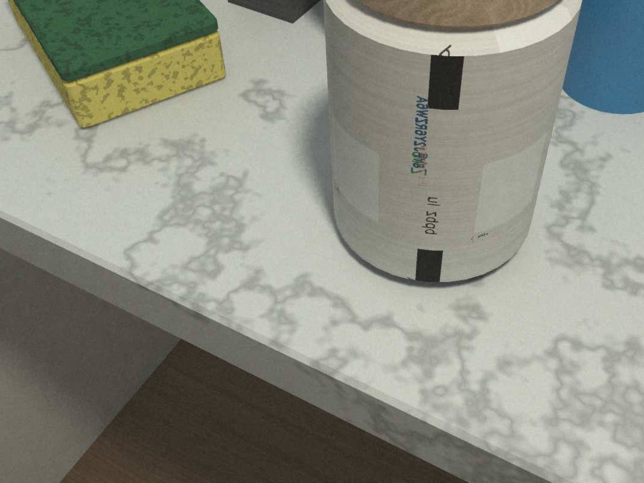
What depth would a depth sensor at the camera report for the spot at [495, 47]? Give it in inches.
7.8 in
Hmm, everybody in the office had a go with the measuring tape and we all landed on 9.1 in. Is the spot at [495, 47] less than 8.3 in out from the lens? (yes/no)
No
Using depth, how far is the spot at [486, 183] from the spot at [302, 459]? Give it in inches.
35 in
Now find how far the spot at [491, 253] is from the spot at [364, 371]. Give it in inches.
2.8 in
